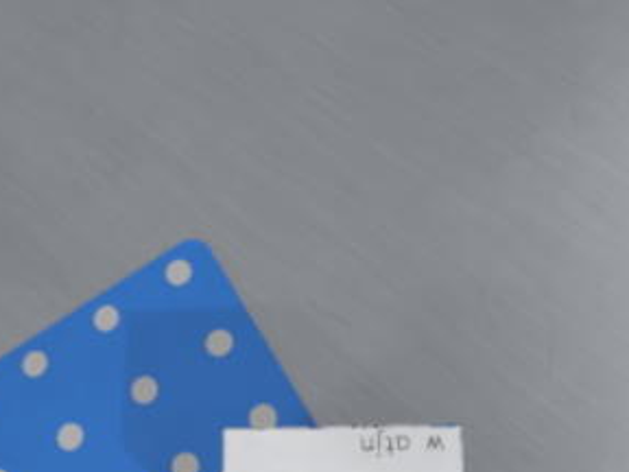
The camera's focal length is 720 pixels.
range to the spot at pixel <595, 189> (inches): 12.5
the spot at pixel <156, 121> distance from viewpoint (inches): 14.2
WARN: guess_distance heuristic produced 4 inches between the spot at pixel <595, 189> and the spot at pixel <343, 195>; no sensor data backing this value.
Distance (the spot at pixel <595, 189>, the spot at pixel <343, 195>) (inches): 4.2
